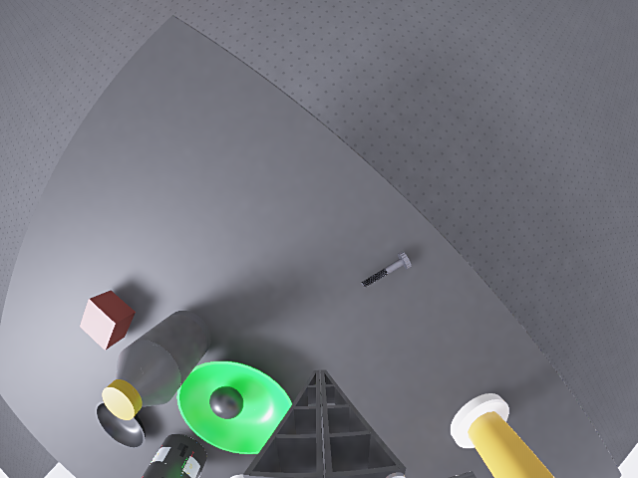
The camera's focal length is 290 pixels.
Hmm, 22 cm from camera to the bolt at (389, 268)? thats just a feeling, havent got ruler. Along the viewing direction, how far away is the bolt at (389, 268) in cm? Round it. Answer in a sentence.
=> I'd say 29 cm.
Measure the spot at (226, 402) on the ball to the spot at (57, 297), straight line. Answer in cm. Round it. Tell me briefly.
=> About 29 cm.
